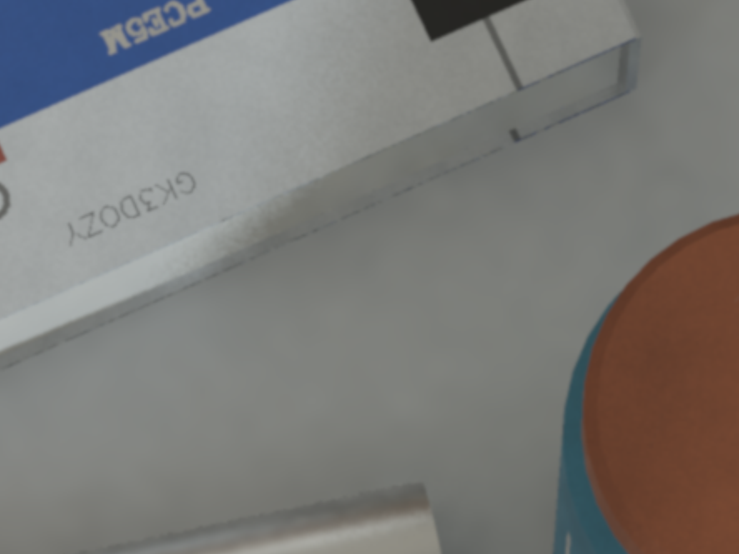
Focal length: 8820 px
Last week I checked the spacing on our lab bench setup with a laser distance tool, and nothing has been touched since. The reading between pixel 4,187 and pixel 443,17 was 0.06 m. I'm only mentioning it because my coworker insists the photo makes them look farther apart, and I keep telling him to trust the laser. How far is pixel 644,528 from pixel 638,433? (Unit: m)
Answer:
Straight line: 0.01 m.
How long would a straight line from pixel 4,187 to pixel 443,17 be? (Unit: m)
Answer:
0.06 m, as you mentioned.
